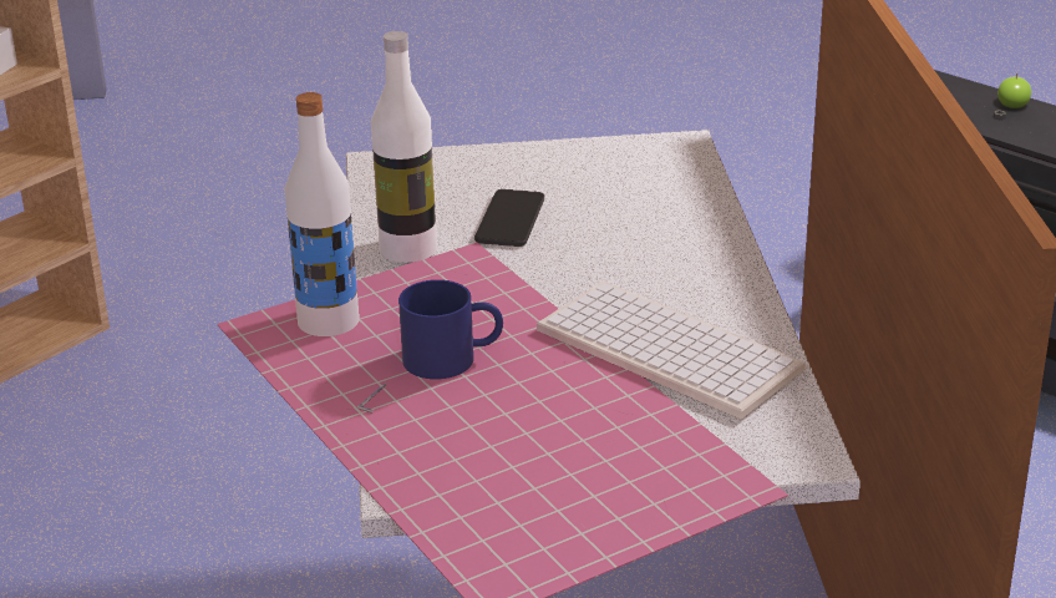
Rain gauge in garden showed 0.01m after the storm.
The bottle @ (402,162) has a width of 0.07m.
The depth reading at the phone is 2.46m.
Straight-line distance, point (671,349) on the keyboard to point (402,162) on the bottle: 0.43m.
